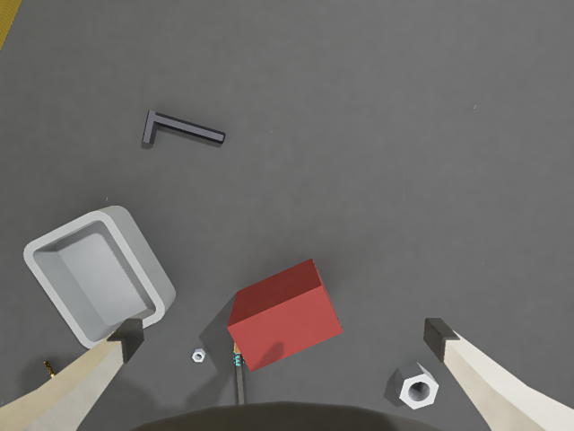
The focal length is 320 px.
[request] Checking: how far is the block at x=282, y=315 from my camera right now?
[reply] 22 centimeters.
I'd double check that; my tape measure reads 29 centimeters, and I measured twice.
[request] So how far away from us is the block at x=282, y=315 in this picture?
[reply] 29 centimeters.
